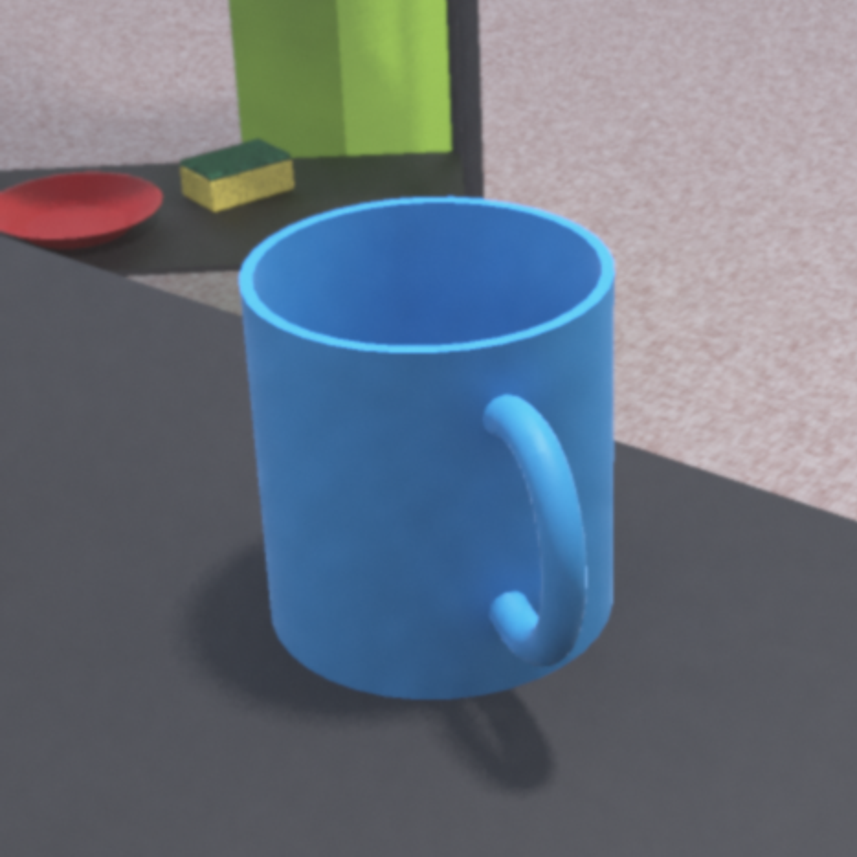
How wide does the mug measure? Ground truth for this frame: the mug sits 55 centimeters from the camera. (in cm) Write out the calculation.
Distance ≈ 55.0 cm (from the question)
Edge pixels: (255, 448), (612, 448)
Apparent span = 612 − 255 = 357 px
Focal length ≈ 1920 px
True span = distance × apparent span ÷ focal length = 55.0 × 357 ÷ 1920 = 10.2 cm
